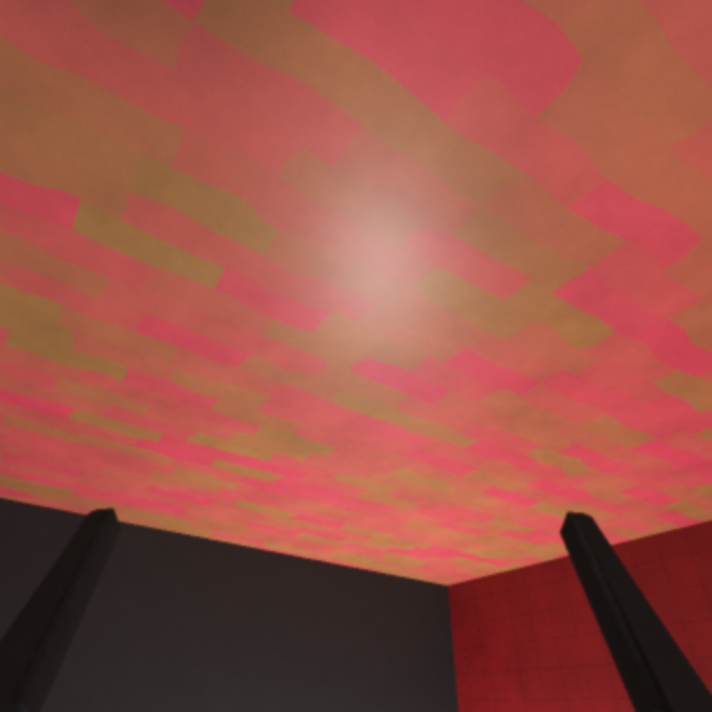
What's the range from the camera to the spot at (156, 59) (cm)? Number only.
20.3

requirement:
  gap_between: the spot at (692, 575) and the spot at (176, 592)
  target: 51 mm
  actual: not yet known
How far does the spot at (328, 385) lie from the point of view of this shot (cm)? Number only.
39.9

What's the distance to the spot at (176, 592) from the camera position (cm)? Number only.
68.4

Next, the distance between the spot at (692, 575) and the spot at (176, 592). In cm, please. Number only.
66.4

